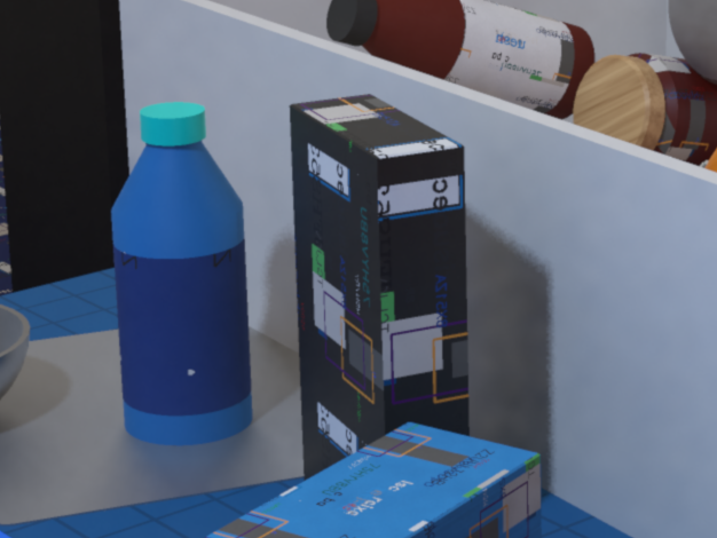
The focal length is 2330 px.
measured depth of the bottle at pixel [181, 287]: 42.3 inches
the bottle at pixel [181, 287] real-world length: 6.4 inches
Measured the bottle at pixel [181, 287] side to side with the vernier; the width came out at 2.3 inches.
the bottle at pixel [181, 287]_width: 2.3 inches
